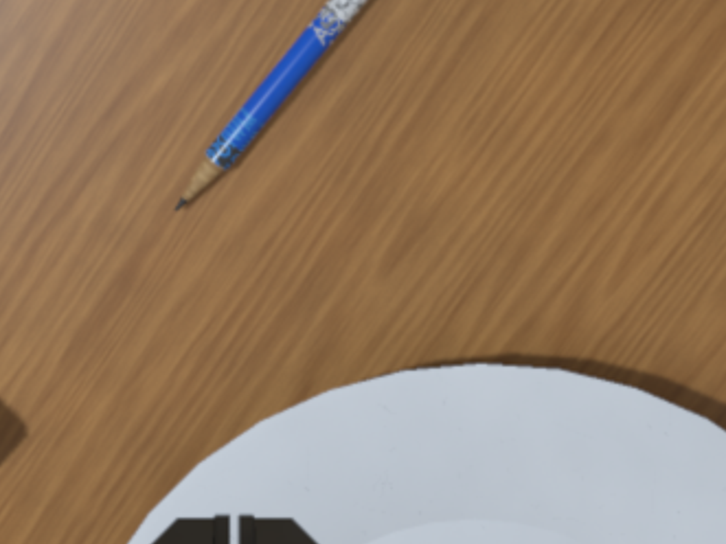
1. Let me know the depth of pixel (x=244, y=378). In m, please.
approx. 0.327 metres
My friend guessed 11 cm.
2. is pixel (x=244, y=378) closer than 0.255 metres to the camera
no
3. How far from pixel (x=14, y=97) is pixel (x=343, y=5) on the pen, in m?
approx. 0.084 metres
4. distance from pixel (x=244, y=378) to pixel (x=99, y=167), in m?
approx. 0.065 metres
